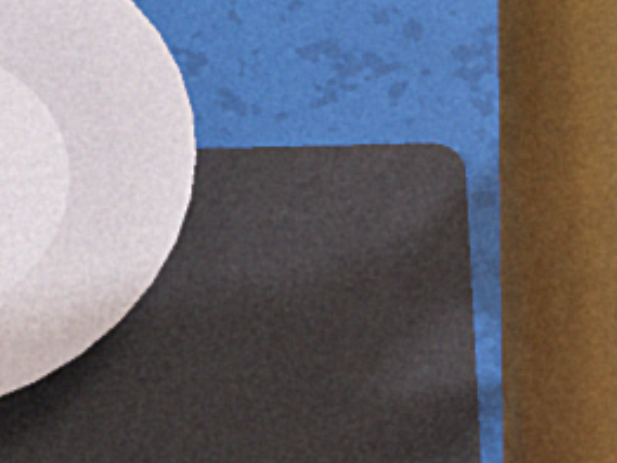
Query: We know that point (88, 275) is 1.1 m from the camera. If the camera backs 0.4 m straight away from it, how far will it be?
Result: It works out to 1.5 m.
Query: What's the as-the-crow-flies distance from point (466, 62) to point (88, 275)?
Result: Straight line: 0.16 m.
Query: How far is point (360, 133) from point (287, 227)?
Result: Straight line: 0.05 m.
